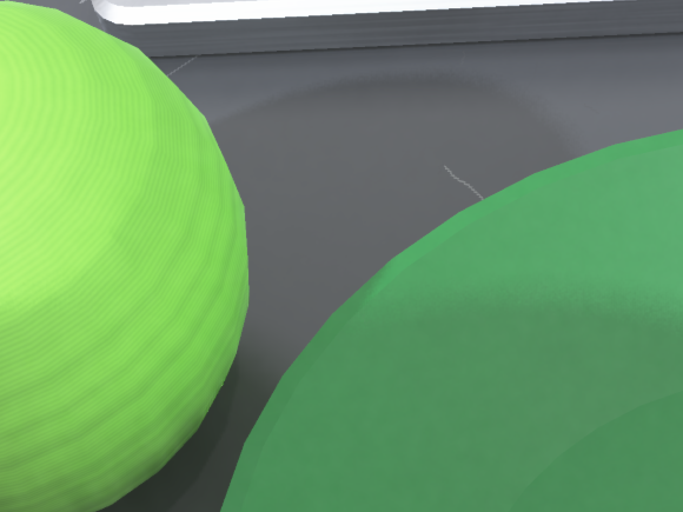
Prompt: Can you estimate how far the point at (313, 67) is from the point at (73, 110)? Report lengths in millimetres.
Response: Approximately 97 millimetres

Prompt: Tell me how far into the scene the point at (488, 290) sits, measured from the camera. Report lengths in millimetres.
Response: Approximately 505 millimetres

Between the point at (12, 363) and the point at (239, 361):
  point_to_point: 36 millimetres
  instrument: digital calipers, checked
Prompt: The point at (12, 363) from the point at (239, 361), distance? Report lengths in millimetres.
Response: 36 millimetres

